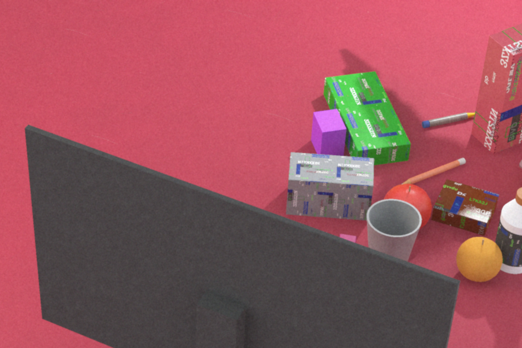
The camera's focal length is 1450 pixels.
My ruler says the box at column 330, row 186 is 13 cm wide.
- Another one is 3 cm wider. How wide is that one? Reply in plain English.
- Going by the figure you gave, it's 16 cm.
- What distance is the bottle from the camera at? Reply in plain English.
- The camera is 215 cm from the bottle.
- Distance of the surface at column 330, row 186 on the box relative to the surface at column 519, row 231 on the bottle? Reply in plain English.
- It comes to 30 cm.
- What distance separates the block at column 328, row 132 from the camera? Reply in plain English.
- The camera is 235 cm from the block at column 328, row 132.
